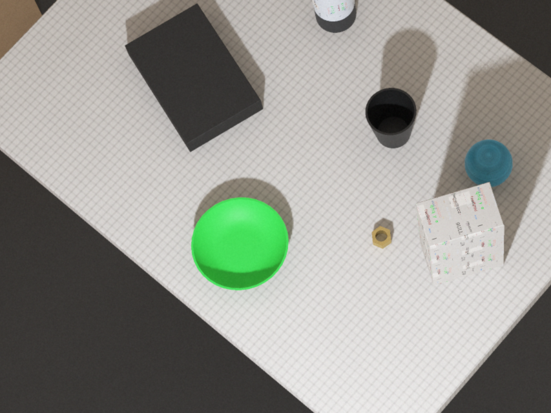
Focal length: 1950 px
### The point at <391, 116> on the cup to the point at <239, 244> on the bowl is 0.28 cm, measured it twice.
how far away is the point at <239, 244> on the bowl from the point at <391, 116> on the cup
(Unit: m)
About 0.28 meters, going by the photo. Is 0.28 cm a typo?

